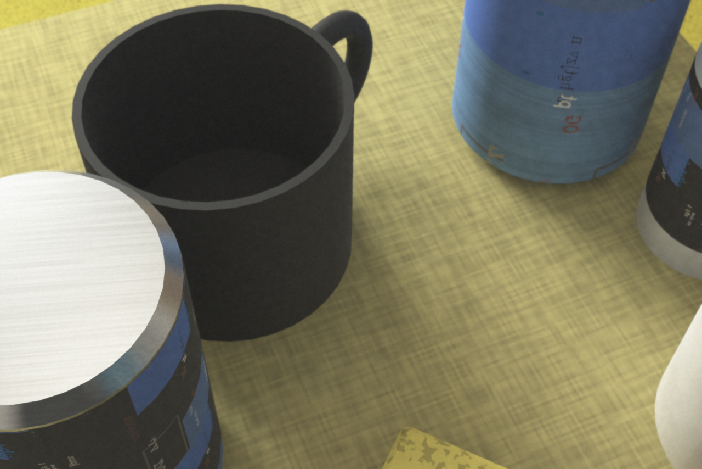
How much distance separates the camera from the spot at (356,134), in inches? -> The spot at (356,134) sits about 16.3 inches away.
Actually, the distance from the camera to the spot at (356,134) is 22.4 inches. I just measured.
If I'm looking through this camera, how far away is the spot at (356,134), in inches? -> The answer is 22.4 inches.
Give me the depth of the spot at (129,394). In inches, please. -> The depth is 12.5 inches.
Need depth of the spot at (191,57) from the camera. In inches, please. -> That's 19.5 inches.
